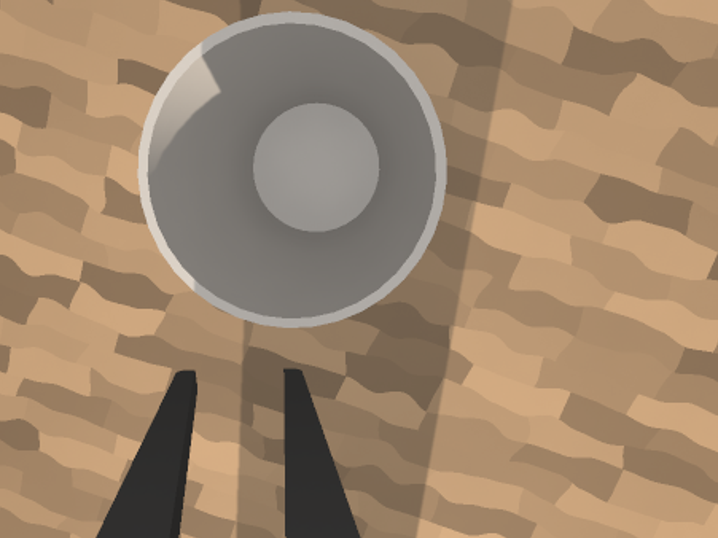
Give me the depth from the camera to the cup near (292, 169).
294mm

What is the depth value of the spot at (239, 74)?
213mm

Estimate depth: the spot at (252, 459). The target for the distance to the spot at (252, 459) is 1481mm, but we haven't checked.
324mm

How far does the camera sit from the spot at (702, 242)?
304mm

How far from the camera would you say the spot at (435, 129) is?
185mm

